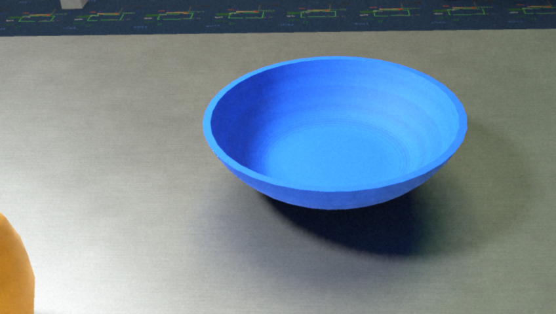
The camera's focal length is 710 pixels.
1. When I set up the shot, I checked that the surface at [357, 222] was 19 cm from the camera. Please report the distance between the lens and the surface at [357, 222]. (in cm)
19 cm
